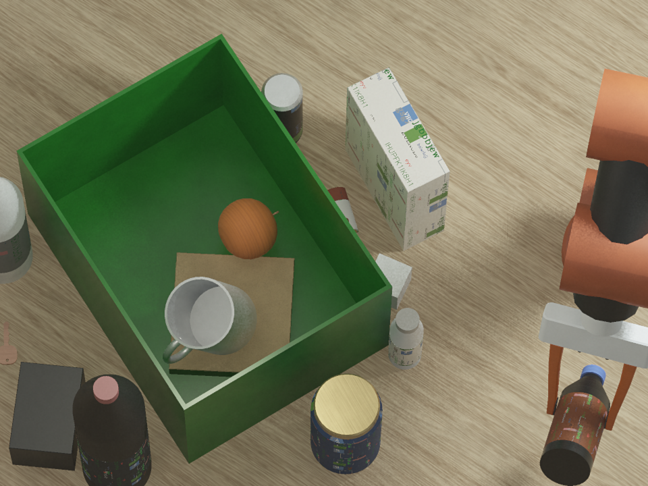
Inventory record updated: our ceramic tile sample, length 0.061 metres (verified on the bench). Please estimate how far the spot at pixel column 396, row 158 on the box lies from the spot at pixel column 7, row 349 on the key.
0.57 metres.
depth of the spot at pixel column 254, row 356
4.97 metres.
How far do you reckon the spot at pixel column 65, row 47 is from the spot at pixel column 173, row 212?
0.28 metres.
